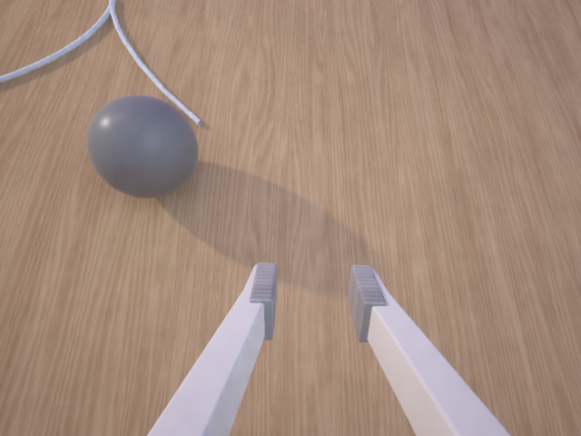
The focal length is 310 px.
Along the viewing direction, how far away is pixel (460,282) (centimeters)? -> About 23.6 centimeters.
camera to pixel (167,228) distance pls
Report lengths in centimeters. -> About 22.1 centimeters.
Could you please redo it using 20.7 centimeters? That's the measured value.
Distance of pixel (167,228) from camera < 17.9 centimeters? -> No.
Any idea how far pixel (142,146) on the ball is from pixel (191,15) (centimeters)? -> About 18.7 centimeters.
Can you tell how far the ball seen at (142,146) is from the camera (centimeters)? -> About 16.3 centimeters.
